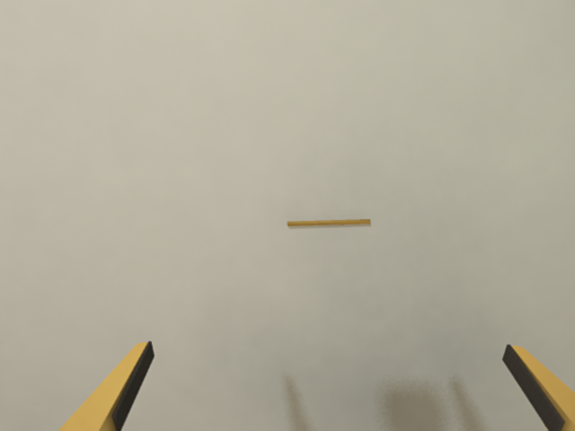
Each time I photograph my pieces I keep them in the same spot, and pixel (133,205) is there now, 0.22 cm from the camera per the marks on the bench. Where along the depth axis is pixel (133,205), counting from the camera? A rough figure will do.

About 22 cm, going by the photo. Is 0.22 cm a typo?

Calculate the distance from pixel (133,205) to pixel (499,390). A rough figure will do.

31 cm

